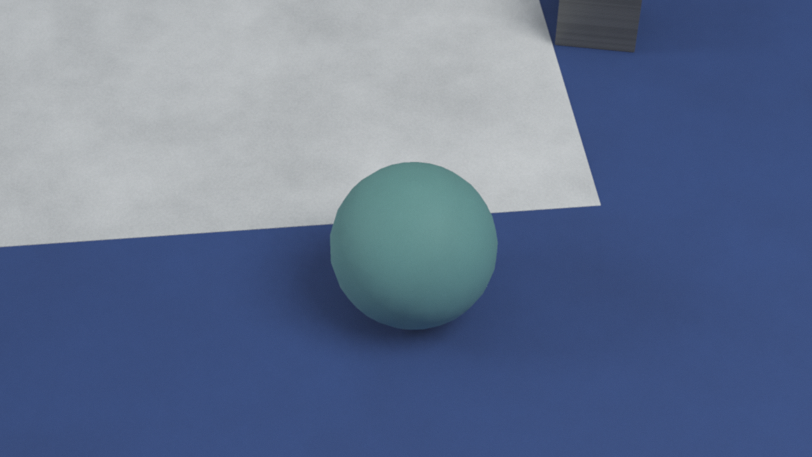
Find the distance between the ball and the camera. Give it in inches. 19.4 in.
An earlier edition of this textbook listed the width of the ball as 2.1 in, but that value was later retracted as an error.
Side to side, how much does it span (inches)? 2.2 in.
